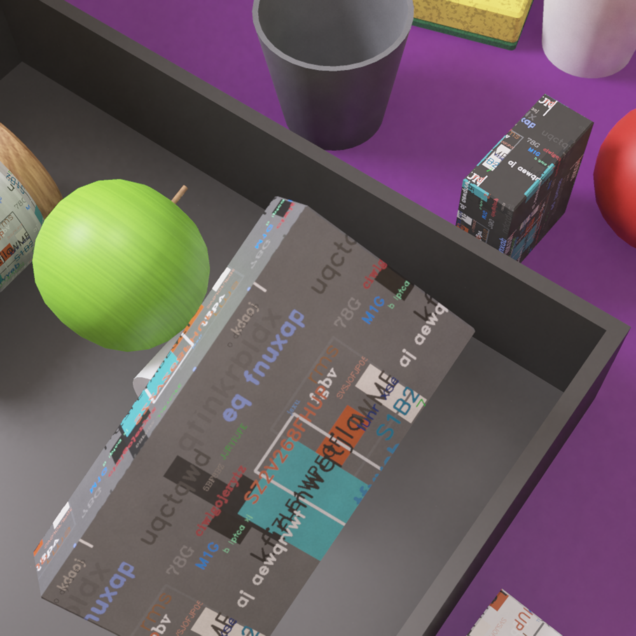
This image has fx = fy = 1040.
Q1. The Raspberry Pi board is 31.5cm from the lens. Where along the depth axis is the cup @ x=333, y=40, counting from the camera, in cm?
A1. Approximately 60.8 centimetres.

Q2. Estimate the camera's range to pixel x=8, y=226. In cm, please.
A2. Pixel x=8, y=226 sits about 50.2 centimetres away.

